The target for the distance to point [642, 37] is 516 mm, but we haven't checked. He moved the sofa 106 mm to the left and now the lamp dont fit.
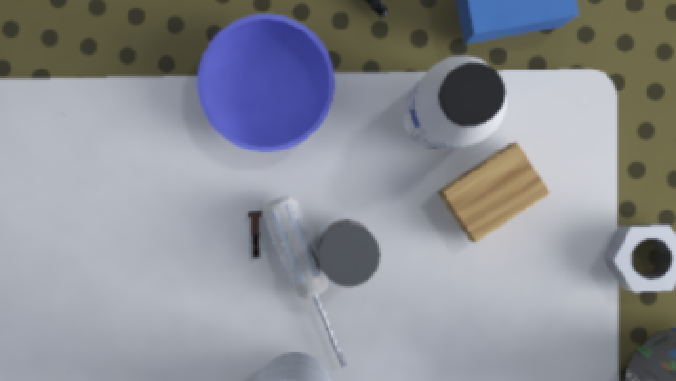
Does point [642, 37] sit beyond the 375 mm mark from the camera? yes
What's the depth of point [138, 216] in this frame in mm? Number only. 483
